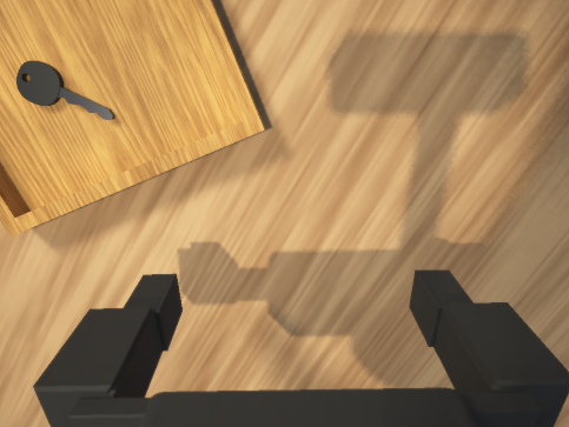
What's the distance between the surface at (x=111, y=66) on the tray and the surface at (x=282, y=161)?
95 millimetres
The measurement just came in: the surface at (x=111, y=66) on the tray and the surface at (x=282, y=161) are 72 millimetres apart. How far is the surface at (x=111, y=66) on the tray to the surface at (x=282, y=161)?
72 millimetres
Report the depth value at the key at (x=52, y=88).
128 millimetres
